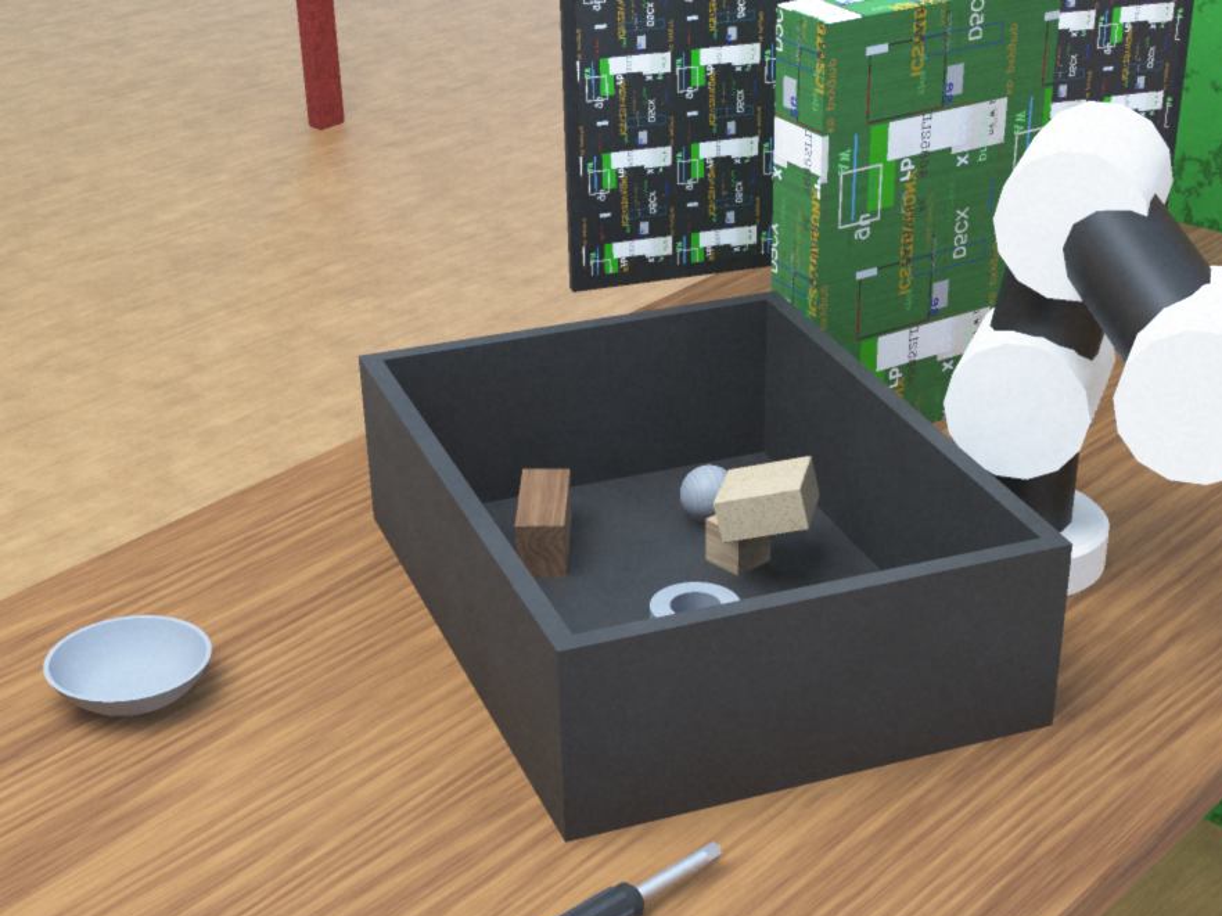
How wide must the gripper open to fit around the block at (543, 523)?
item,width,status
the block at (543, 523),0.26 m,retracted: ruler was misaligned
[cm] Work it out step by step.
Depth ≈ 132.6 cm
Opposite edges: (516, 523), (570, 523)
Apparent span = 570 − 516 = 54 px
Focal length ≈ 2070 px
Real span = depth × apparent span / focal length = 132.6 × 54 / 2070 = 3.5 cm
